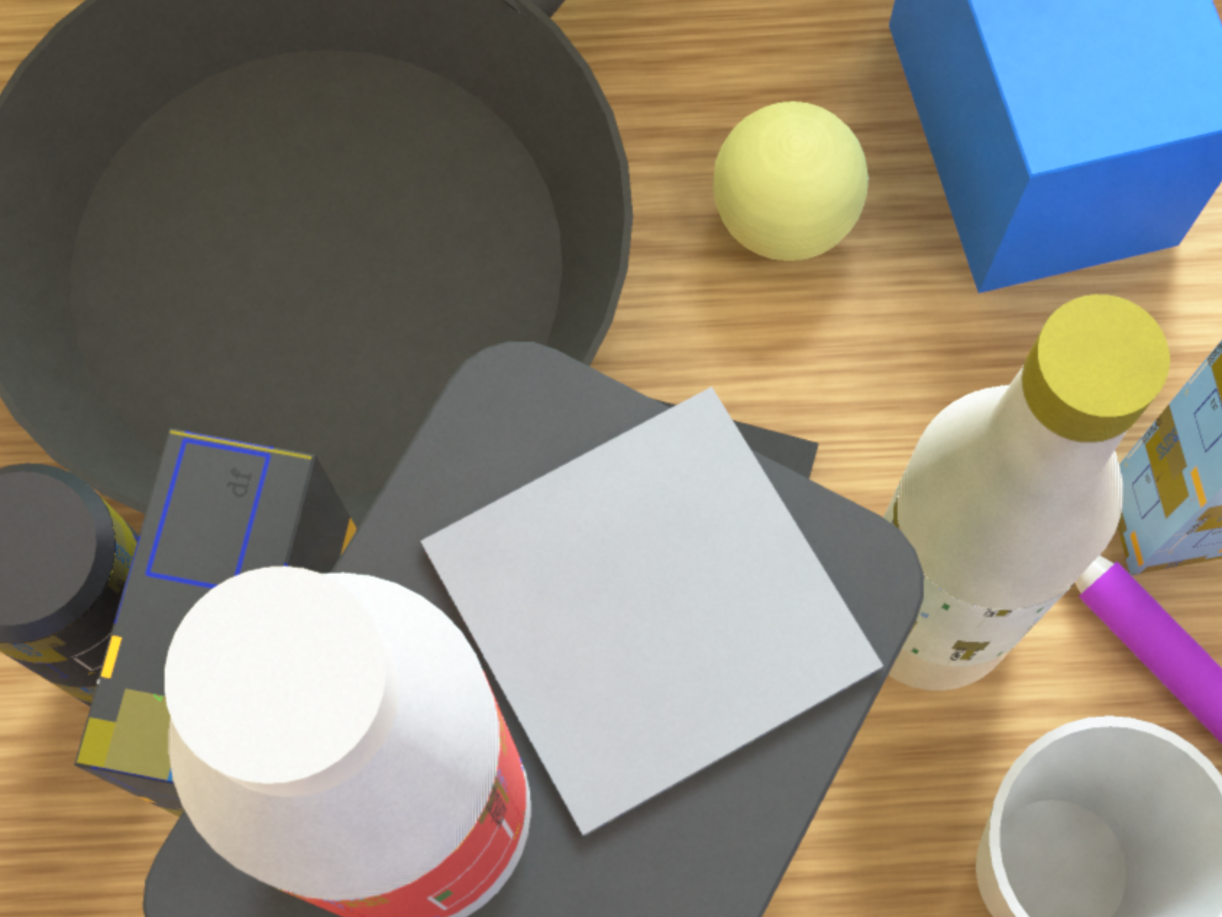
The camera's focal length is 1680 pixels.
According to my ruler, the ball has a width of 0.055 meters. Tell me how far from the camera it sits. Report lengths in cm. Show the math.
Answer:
True size = 5.5 cm (from the question)
Endpoints: (734, 236), (846, 125)
Apparent size = √((846 − 734)² + (236 − 125)²) = 158 px
Depth = focal length × true size / apparent size = 1680 × 5.5 / 158 = 58.5 cm
